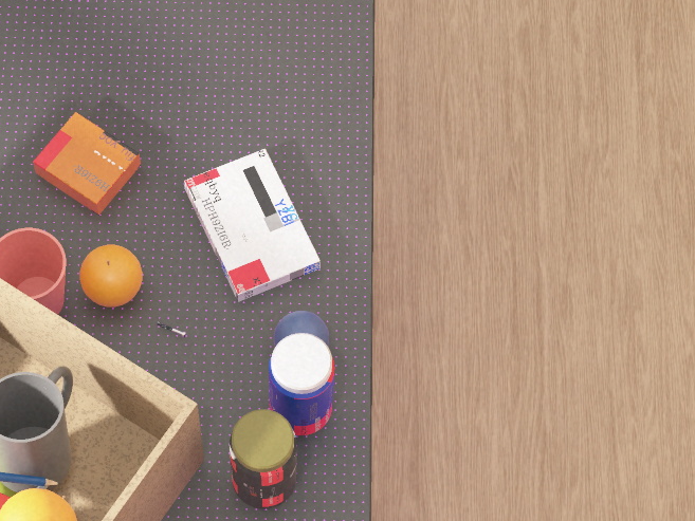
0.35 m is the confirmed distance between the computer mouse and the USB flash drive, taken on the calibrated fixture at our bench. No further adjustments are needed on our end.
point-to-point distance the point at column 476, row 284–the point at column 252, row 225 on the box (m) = 0.8
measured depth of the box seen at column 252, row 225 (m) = 2.08
